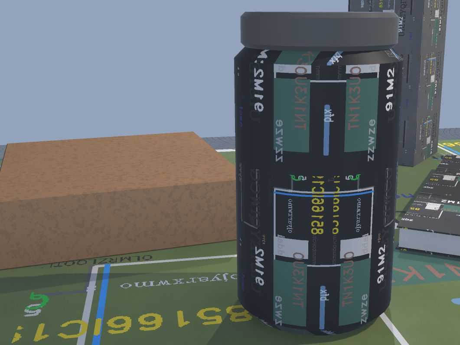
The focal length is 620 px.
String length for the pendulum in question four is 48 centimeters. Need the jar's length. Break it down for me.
Distance from the camera ≈ 25.5 cm
Opposite edges: (319, 11), (319, 335)
Size in the image = 335 - 11 = 324 px
Real size = distance from the camera × size in the image / focal length = 25.5 × 324 / 620 = 13.3 cm
